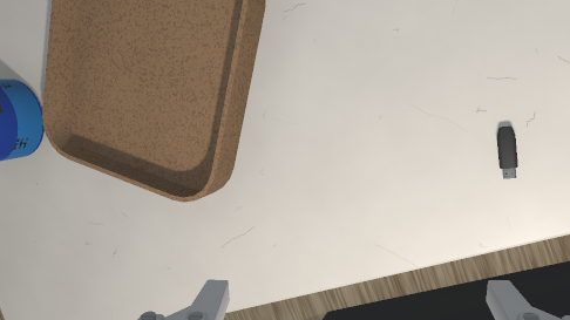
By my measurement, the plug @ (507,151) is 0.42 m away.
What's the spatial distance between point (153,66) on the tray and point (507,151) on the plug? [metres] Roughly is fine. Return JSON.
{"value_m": 0.37}
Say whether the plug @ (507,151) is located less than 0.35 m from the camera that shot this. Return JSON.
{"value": false}
